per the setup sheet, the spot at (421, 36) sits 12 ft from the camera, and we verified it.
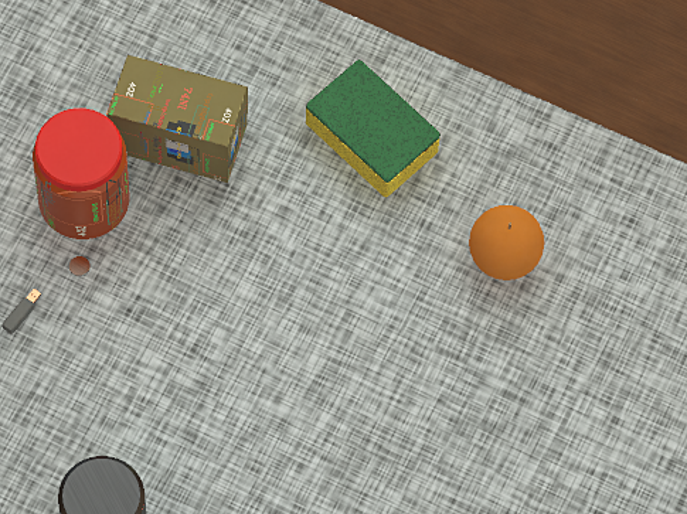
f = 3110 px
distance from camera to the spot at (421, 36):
12 ft
